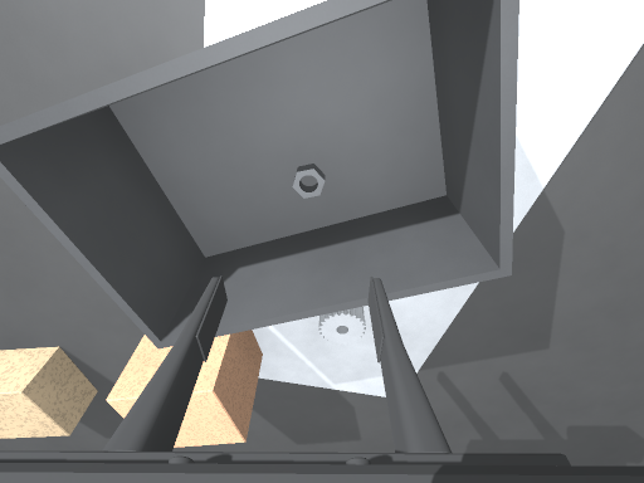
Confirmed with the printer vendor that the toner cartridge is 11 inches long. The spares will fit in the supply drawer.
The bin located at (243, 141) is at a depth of 8.1 inches.
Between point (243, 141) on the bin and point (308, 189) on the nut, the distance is 2.1 inches.
